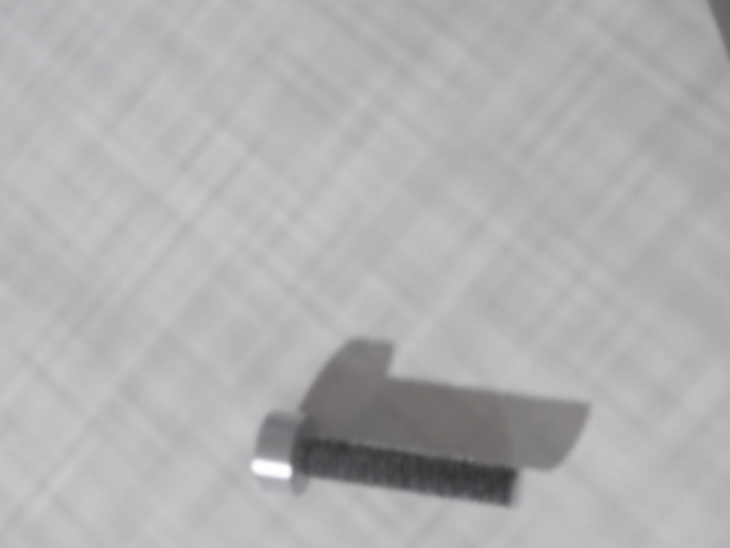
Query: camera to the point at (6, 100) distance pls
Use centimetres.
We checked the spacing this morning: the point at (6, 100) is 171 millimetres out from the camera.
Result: Depth: 17.1 centimetres.
